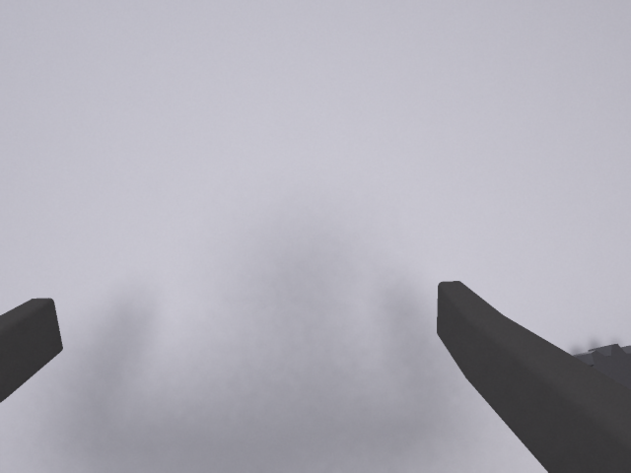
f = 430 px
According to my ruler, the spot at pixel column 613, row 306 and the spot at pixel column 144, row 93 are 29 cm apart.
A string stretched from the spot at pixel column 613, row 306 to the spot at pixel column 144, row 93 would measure 29 cm.
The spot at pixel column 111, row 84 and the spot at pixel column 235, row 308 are 17 cm apart.
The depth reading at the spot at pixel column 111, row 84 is 28 cm.
